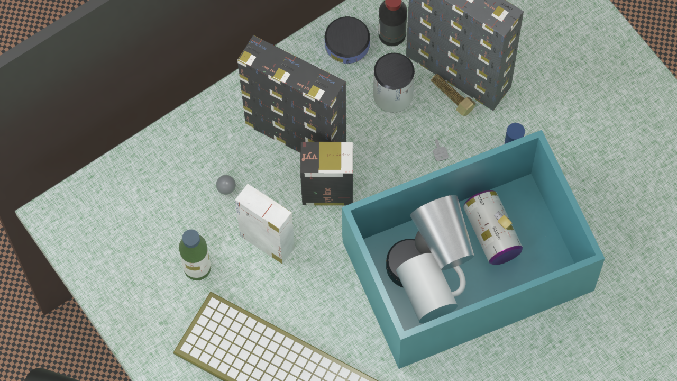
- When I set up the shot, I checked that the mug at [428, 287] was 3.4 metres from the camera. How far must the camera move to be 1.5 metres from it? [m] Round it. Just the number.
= 1.9
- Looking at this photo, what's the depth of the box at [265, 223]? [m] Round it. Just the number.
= 3.4
